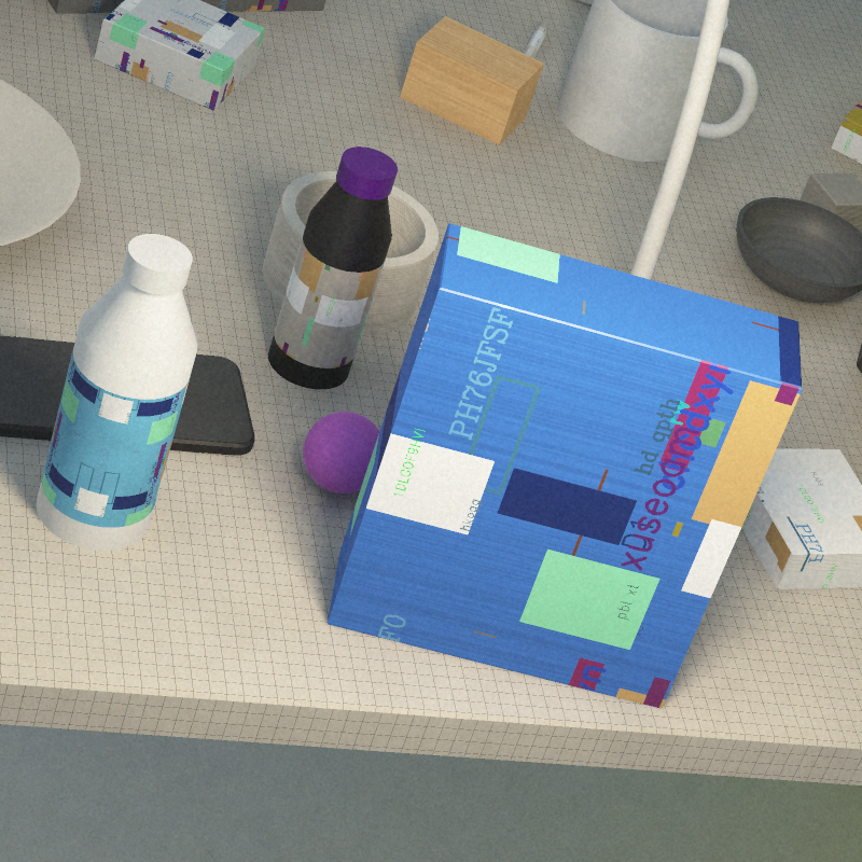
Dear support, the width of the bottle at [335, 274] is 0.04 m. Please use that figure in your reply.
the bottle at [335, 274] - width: 0.04 m
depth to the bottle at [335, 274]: 1.31 m
